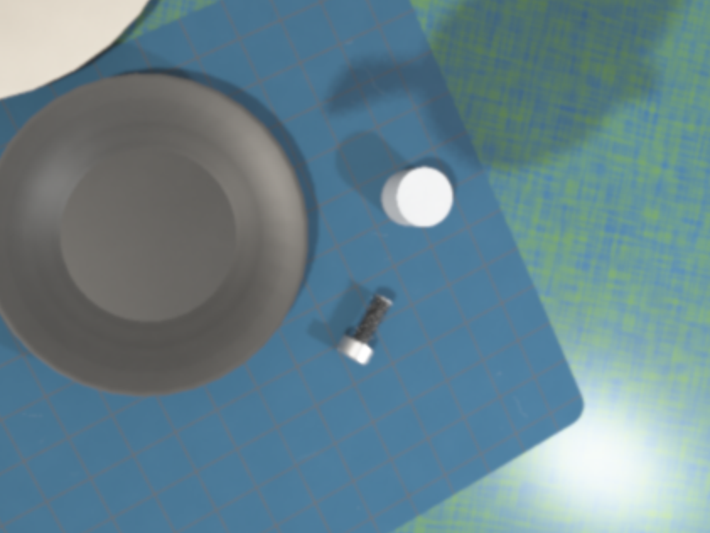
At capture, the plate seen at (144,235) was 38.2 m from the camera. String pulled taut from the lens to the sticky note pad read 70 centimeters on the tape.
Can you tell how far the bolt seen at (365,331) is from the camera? 41.2 centimeters
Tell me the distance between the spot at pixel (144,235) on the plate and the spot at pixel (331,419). 14.5 centimeters
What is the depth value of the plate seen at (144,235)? That 38.2 m doesn't fit this picture. I'd estimate 38.2 centimeters.
